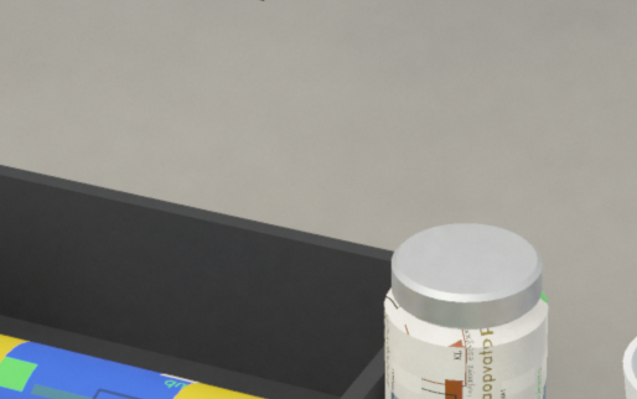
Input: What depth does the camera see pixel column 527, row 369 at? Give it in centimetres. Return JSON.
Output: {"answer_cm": 110.1}
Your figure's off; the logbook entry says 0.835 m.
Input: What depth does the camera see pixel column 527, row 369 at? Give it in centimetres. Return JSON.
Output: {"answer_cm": 83.5}
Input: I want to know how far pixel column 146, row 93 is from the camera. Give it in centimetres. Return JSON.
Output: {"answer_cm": 115}
